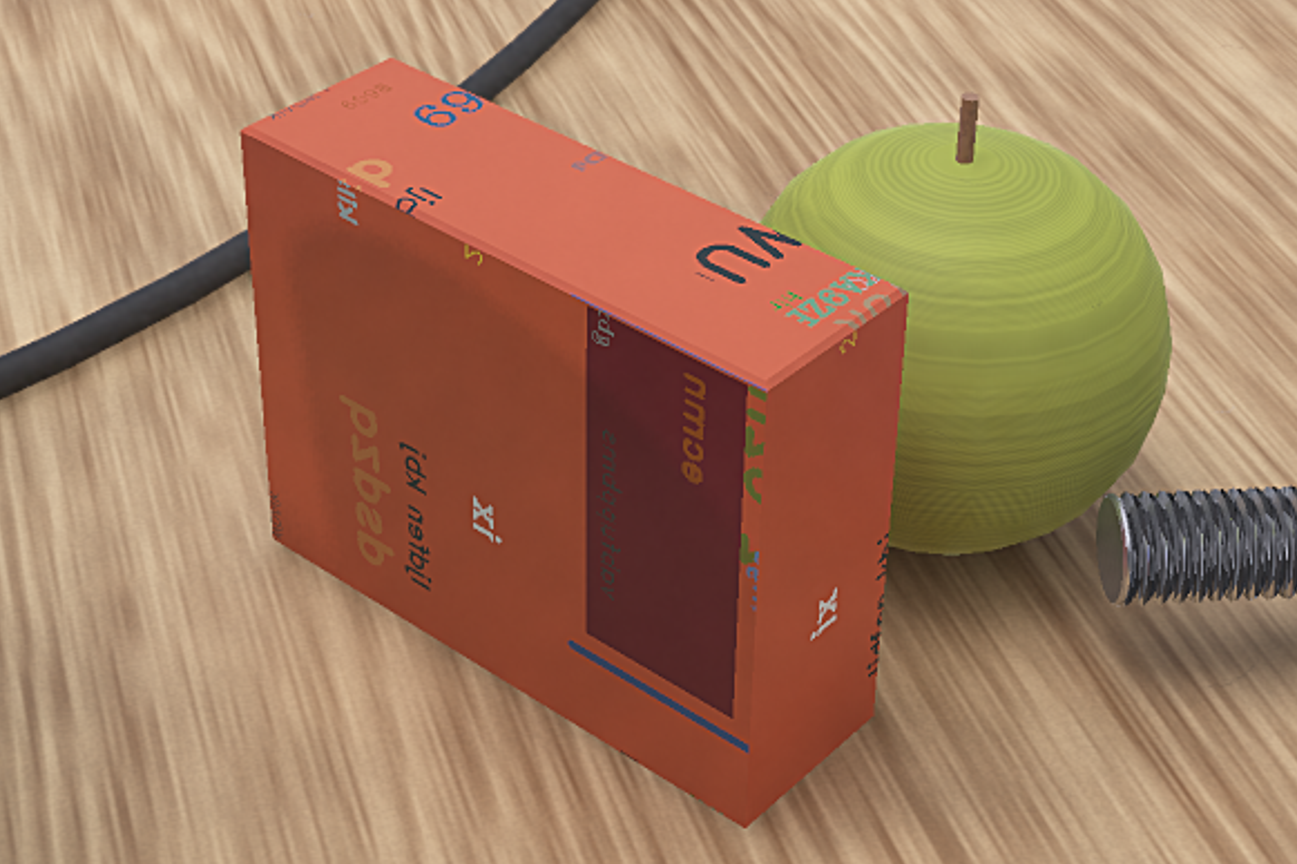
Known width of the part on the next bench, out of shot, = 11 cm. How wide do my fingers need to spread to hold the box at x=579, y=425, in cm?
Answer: Close to 9.5 cm.
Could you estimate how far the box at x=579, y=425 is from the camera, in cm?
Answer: The camera is 31.3 cm from the box at x=579, y=425.
